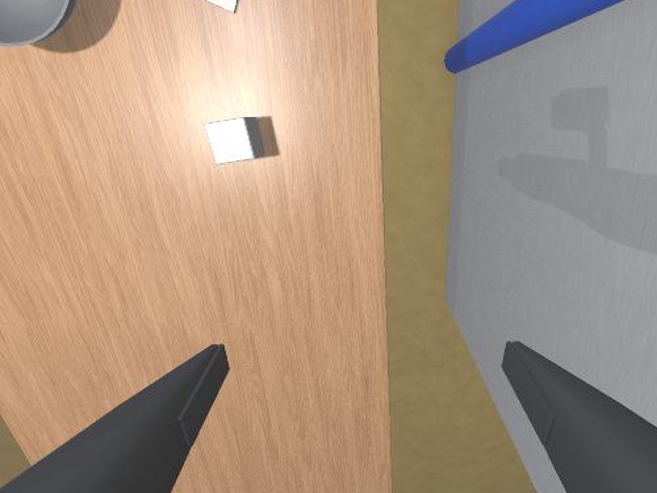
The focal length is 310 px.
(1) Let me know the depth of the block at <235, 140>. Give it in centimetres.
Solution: 35.1 centimeters
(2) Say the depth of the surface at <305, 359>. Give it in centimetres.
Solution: 52.9 centimeters
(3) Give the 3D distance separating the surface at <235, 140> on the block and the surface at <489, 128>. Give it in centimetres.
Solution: 72.2 centimeters
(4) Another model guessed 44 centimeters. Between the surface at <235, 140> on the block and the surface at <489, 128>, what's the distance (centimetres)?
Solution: 72.2 centimeters
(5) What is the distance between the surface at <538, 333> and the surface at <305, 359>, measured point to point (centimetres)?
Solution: 49.1 centimeters
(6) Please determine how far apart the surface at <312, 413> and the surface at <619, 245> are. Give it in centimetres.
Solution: 55.6 centimeters
